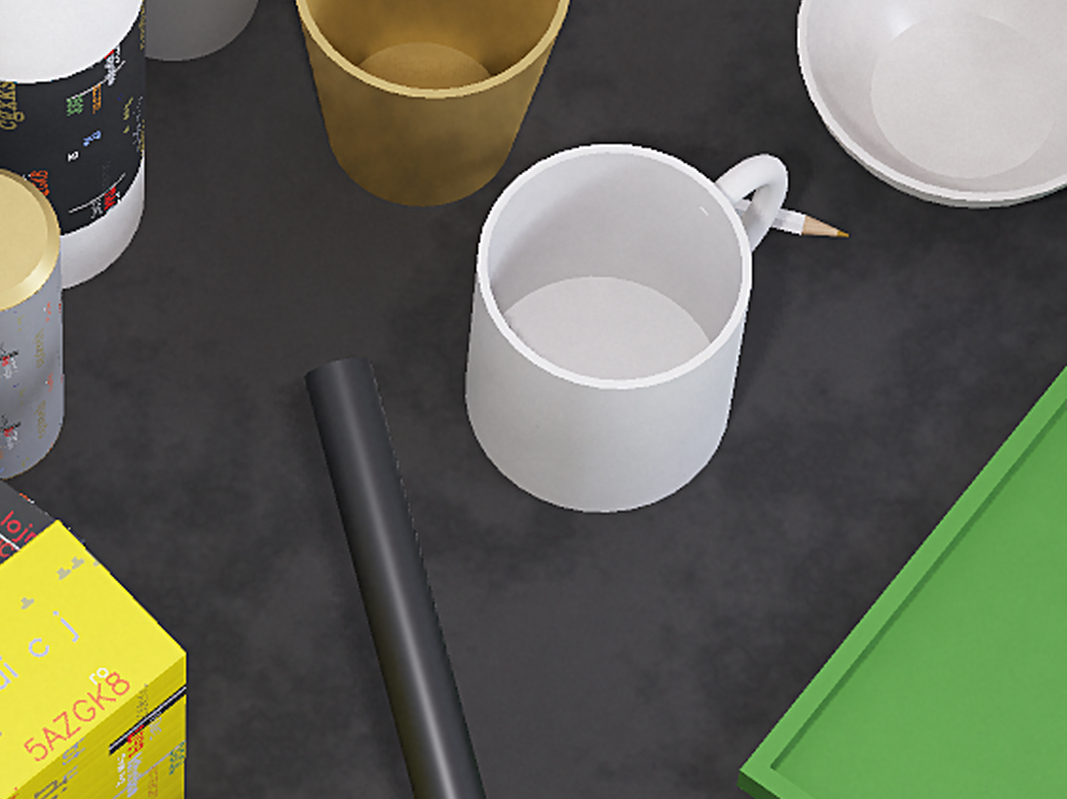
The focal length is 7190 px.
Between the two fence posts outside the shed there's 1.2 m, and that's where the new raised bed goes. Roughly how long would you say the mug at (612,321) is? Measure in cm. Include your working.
Distance ≈ 236.5 cm
Edges: (558, 505), (650, 150)
Apparent size = √((650 - 558)² + (505 - 150)²) = 367 px
Actual size = distance · apparent size / focal length = 236.5 · 367 / 7190 = 12.1 cm
